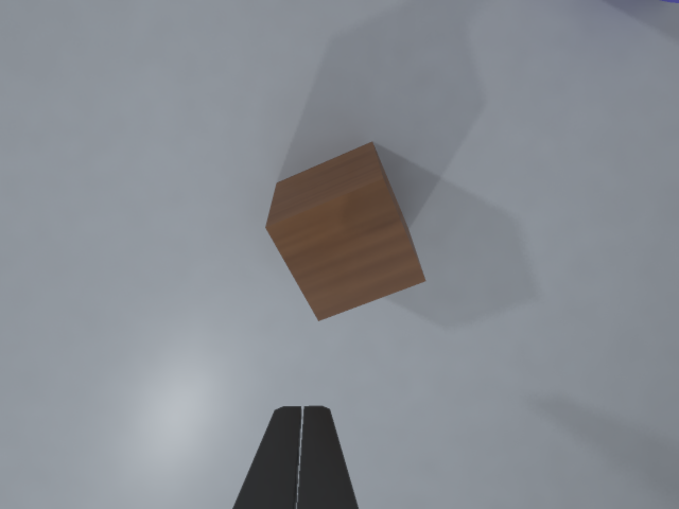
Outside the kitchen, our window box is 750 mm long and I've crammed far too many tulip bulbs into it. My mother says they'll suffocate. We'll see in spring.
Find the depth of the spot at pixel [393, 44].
167 mm
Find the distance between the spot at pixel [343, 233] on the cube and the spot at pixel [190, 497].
203 mm
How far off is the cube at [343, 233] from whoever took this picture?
157 mm
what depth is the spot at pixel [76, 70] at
169 mm
